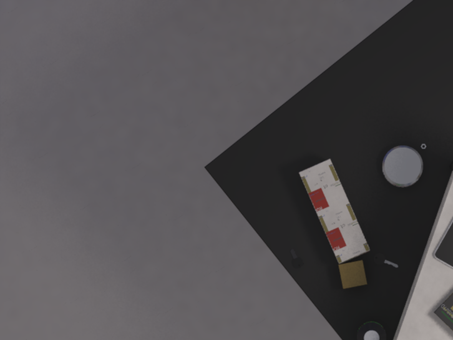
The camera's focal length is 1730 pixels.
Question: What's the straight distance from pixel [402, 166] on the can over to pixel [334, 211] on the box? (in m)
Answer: 0.17 m

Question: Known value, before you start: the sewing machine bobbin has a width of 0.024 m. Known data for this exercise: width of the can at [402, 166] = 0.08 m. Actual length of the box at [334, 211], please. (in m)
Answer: 0.2 m

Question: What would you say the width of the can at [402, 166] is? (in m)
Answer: 0.08 m

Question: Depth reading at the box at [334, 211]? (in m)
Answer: 3.42 m

